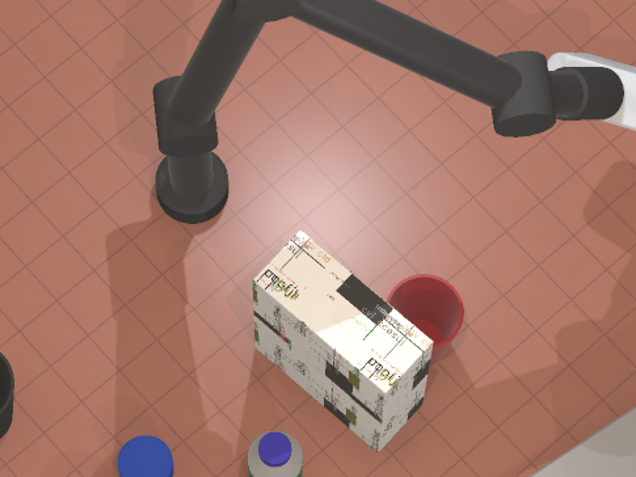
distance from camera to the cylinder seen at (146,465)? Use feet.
8.1 feet
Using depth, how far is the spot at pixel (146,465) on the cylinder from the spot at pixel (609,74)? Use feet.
1.8 feet
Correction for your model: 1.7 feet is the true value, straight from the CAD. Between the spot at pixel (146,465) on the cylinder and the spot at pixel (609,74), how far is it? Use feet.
1.7 feet
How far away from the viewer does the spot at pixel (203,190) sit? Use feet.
7.7 feet
